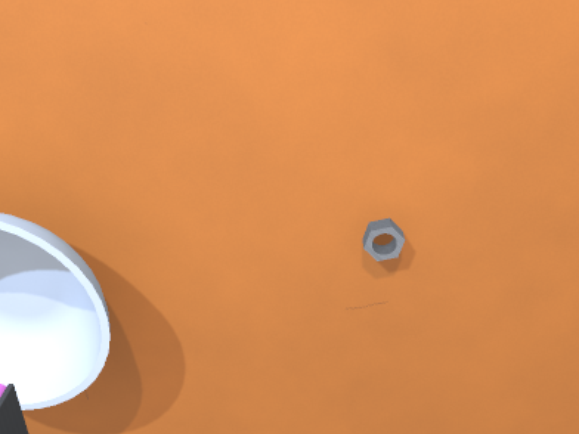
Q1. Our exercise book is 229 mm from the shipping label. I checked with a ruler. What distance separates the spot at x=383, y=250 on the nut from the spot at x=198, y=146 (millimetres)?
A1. 75 mm

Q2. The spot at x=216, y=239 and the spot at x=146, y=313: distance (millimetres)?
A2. 45 mm

